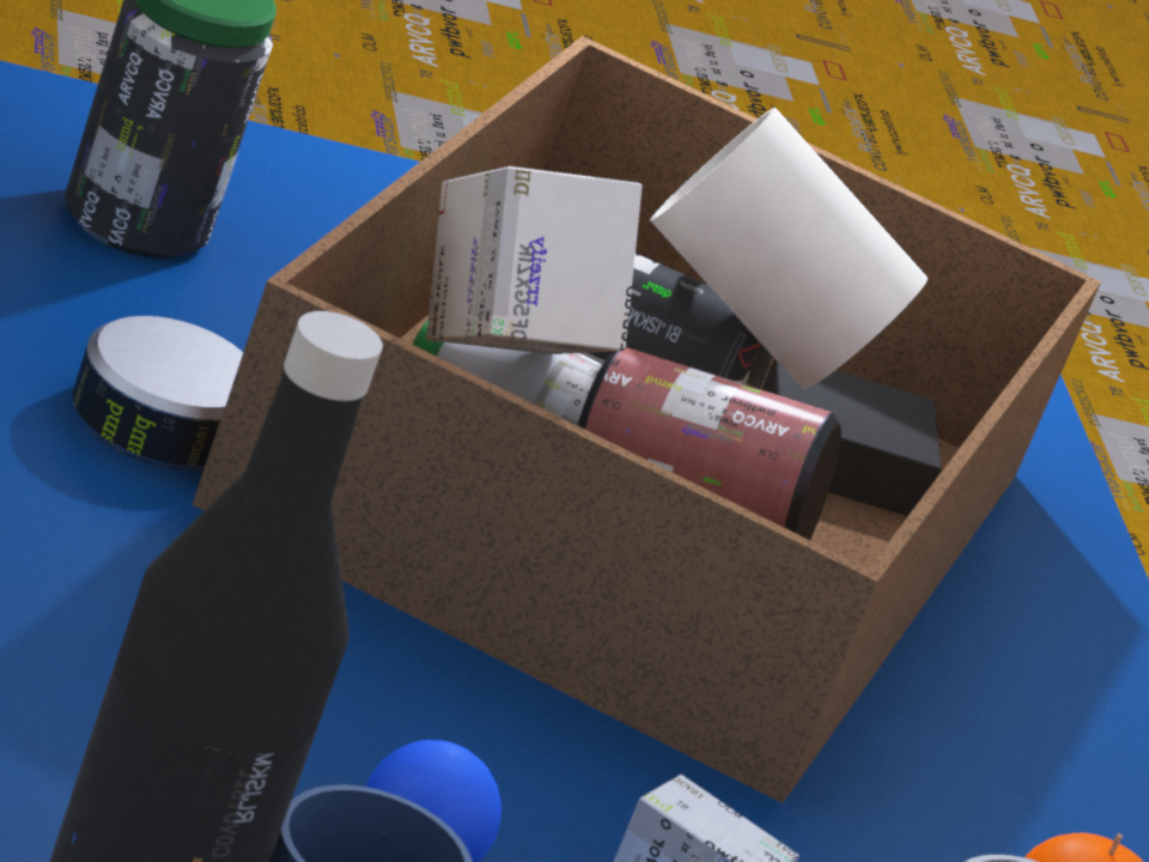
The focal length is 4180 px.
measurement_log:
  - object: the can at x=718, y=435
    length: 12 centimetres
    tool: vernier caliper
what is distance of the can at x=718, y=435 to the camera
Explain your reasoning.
Real size = 12.0 cm (your figure)
Edges: (599, 372), (830, 481)
Apparent size = √((830 - 599)² + (481 - 372)²) = 255 px
Distance from the camera = focal length · real size / apparent size = 4180 · 12.0 / 255 = 196.7 cm
